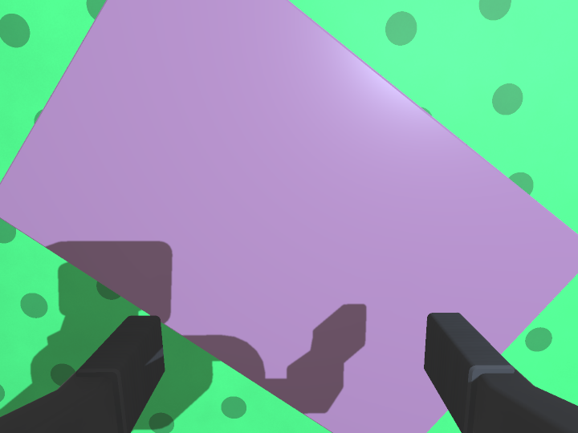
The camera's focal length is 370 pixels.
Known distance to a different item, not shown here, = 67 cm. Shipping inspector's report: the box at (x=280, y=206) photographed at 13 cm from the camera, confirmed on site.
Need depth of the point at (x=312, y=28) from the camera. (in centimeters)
12 cm
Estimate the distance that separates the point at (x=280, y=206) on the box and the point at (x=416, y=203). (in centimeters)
5 cm
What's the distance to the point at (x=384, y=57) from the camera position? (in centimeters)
21 cm
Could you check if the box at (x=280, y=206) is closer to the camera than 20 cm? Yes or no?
yes
